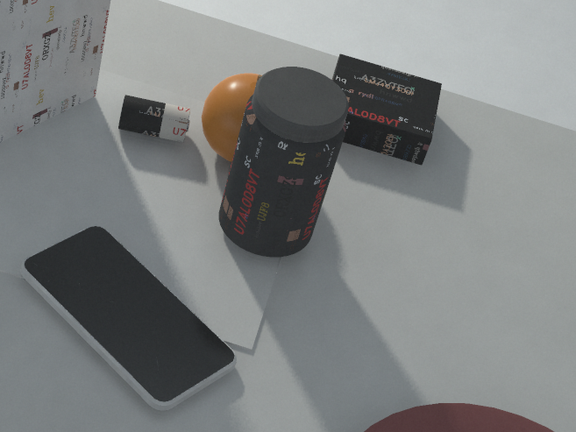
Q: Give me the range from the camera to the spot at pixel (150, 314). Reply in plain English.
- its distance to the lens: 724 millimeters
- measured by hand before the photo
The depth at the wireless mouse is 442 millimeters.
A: That's 724 millimeters.
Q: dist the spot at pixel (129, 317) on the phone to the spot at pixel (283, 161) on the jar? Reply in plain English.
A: It comes to 112 millimeters.
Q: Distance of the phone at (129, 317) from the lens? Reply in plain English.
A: It's 719 millimeters away.
